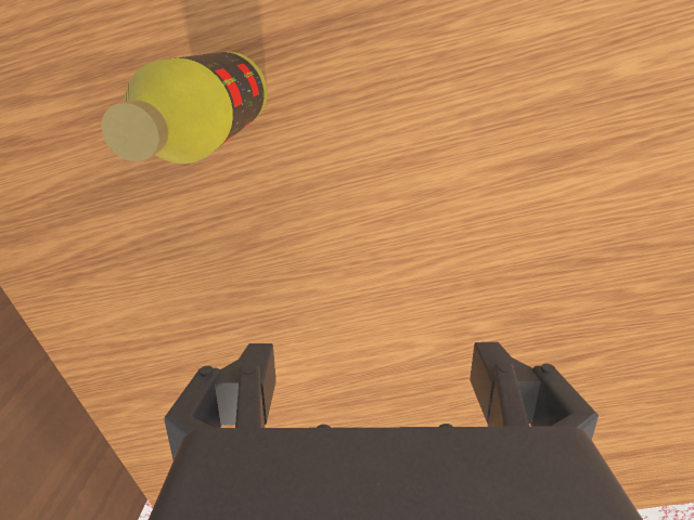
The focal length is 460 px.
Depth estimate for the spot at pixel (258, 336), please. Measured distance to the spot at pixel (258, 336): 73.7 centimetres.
73.7 centimetres.

